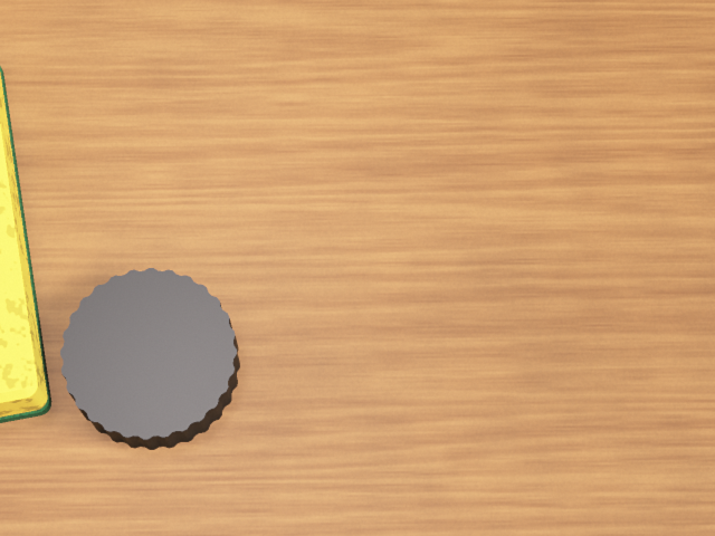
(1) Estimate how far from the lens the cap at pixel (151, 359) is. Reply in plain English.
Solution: Roughly 17.9 inches.
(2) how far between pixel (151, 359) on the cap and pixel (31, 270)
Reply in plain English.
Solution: 1.8 inches
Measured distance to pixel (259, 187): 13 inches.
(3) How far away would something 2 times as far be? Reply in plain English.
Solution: Going by the figure you gave, it's 26 inches.
